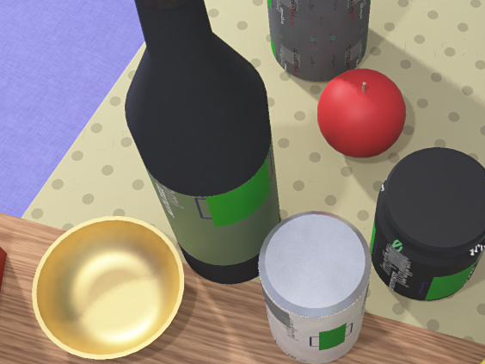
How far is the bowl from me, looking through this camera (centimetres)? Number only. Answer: 59
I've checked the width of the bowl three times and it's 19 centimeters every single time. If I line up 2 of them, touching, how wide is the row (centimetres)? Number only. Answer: 38
